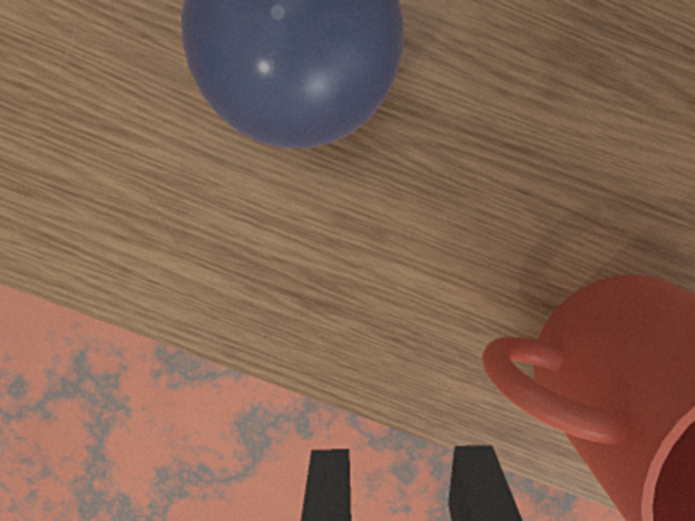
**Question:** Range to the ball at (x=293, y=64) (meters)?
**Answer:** approximately 0.154 m

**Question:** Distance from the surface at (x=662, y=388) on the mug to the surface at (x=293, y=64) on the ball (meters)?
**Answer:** approximately 0.142 m

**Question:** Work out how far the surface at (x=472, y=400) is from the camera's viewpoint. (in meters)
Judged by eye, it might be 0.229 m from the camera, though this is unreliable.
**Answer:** approximately 0.251 m

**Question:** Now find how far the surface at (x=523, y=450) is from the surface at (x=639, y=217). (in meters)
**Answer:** approximately 0.118 m

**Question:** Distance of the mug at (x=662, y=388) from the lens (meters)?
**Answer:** approximately 0.157 m

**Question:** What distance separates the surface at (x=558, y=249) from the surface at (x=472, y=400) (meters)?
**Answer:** approximately 0.079 m

